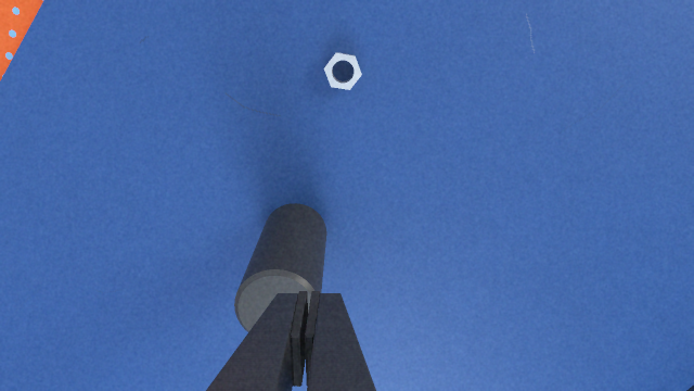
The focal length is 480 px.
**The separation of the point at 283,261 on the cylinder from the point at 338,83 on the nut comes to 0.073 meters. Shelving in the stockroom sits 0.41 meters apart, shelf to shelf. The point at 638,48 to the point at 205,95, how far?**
0.172 meters

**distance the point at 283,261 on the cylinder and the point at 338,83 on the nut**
0.073 meters

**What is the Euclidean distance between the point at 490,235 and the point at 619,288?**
0.068 meters

